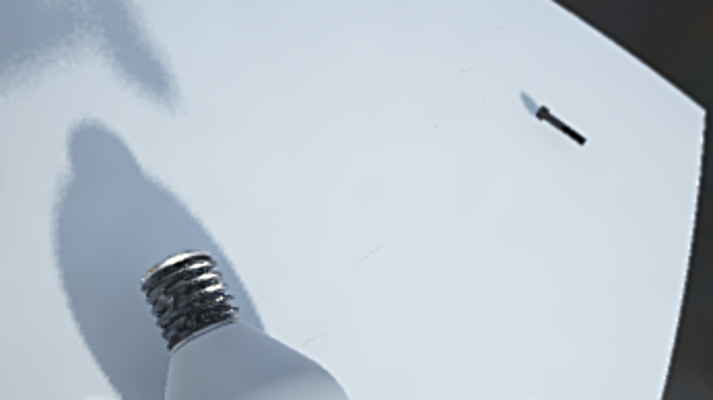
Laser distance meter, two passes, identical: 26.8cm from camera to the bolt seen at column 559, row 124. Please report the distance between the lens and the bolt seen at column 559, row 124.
26.8cm
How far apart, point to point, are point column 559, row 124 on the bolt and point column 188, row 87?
16.7cm
